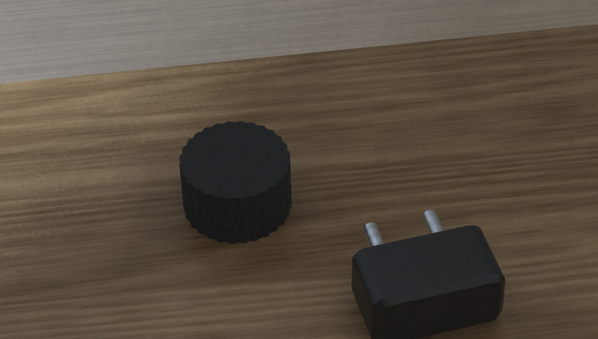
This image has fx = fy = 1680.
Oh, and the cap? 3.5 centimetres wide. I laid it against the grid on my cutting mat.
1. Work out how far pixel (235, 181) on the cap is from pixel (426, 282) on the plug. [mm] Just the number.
73
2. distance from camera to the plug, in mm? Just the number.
499
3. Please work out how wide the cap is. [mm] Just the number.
35
